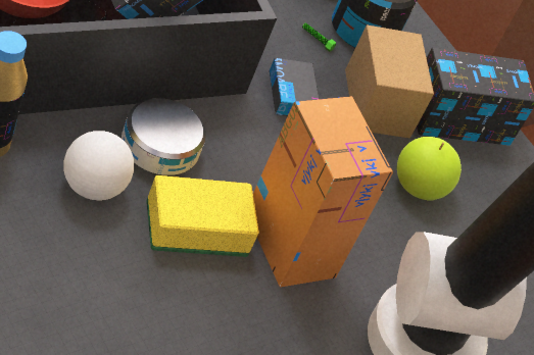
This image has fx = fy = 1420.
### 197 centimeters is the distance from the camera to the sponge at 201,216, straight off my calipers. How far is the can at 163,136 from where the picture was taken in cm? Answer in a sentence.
Relative to the camera, the can at 163,136 sits at a depth of 206 centimeters.

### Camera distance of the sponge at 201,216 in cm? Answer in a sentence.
The camera sees the sponge at 201,216 at a depth of 197 centimeters.

